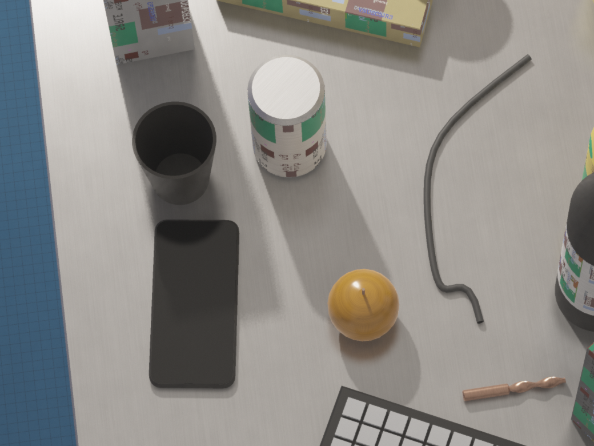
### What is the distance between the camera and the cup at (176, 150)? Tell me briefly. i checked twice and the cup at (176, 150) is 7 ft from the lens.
Based on your figure, 7 ft.

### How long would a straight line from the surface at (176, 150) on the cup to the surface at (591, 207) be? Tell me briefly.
Straight line: 1.2 ft.

